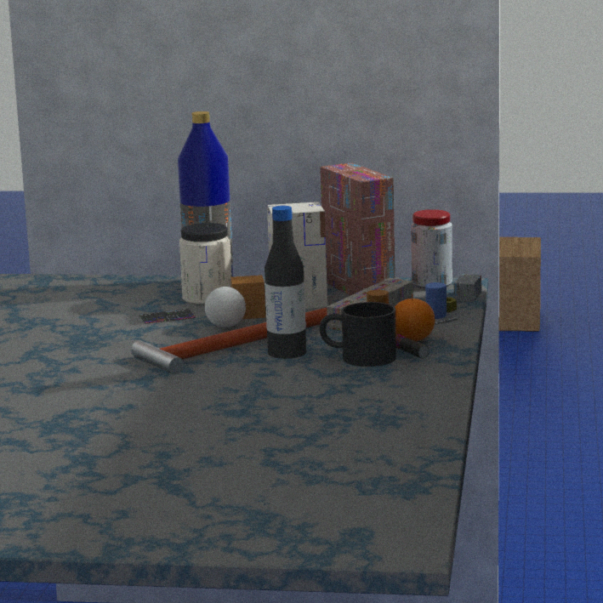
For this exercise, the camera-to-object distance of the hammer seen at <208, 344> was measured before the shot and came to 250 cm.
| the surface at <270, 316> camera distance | 247 cm |
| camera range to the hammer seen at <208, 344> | 250 cm |
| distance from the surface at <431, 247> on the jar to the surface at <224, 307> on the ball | 40 cm |
